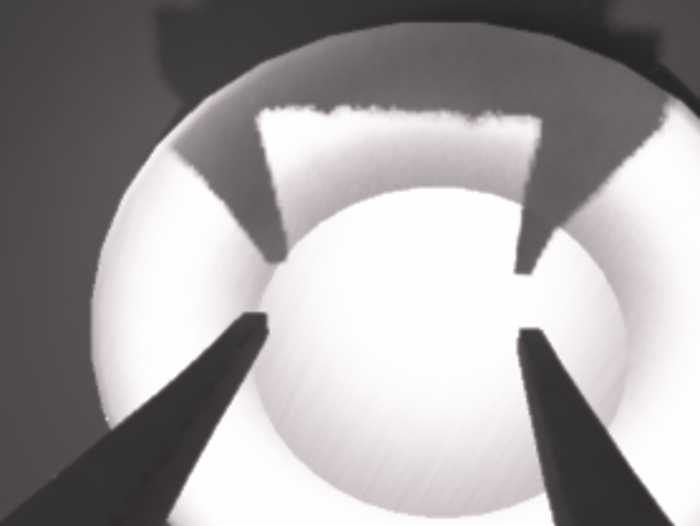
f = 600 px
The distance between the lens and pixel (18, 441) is 9.3 inches.
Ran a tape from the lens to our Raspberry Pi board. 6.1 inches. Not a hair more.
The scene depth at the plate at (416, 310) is 7.4 inches.
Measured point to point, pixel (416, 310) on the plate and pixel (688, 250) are 3.2 inches apart.
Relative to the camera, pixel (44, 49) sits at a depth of 7.1 inches.
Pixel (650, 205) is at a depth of 6.2 inches.
